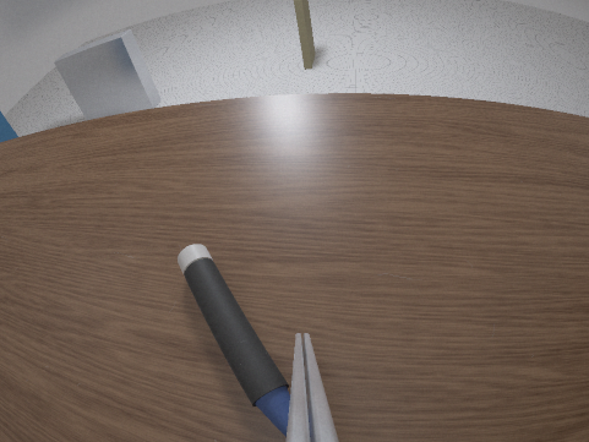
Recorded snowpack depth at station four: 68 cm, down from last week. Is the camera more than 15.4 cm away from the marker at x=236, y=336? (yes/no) no
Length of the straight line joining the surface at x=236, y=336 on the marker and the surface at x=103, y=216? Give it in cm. approx. 15.2 cm
